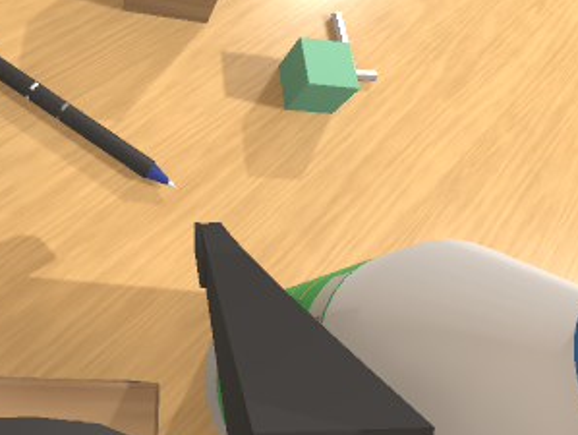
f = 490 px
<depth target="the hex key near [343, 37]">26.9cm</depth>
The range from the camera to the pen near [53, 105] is 18.5cm.
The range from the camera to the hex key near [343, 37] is 26.9cm.
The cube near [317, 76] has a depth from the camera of 22.6cm.
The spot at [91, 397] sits 12.6cm from the camera.
